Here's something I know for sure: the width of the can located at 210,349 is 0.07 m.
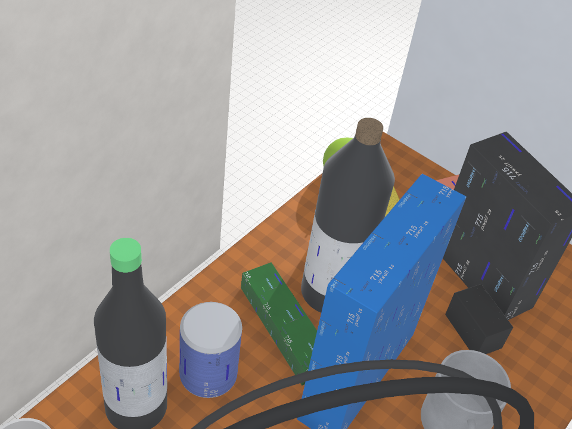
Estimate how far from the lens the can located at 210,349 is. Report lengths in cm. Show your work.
Actual span ~ 7.0 cm (given)
Edges: (179, 349), (239, 350)
Span in the image = sqrt((239 - 179)**2 + (350 - 349)**2) = 60 px
Focal length ~ 810 px
Distance = focal length * actual span / span in the image = 810 * 7.0 / 60 = 94.5 cm
